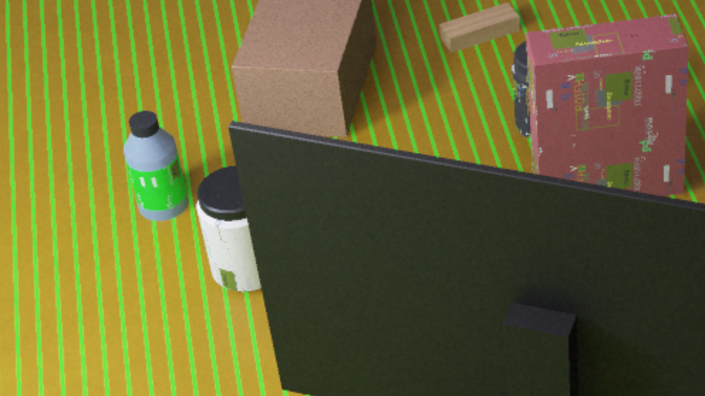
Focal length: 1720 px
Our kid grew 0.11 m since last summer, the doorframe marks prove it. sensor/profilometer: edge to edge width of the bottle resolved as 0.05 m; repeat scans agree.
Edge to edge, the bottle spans 0.05 m.
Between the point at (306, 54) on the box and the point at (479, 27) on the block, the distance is 0.23 m.
